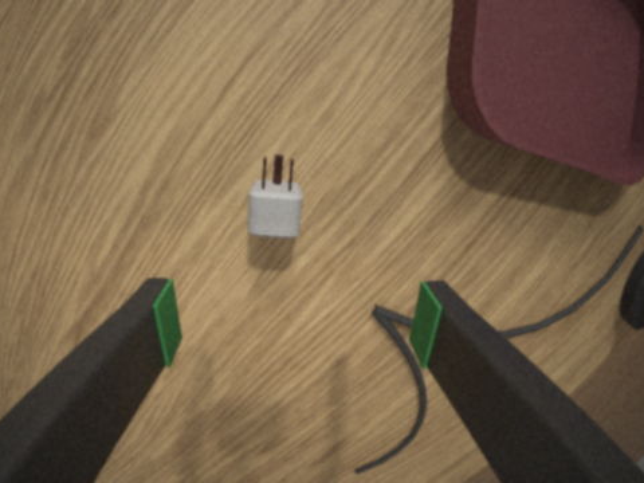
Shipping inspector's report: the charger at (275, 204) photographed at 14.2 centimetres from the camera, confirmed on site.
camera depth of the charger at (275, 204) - 14.2 centimetres
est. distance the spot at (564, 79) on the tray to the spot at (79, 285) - 30.8 centimetres
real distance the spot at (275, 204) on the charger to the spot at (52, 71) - 14 centimetres
